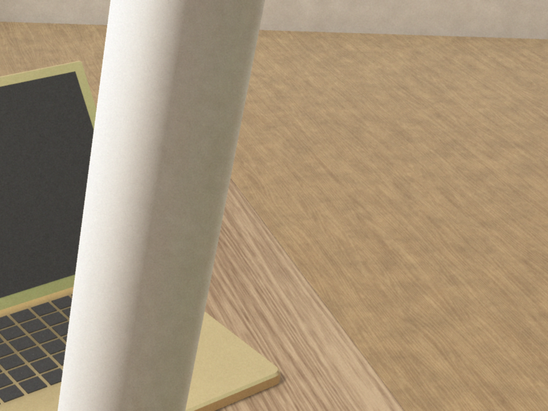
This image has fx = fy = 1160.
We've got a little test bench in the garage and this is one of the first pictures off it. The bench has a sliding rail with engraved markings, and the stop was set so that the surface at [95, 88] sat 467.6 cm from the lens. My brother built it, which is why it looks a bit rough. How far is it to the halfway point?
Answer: 233.8 cm
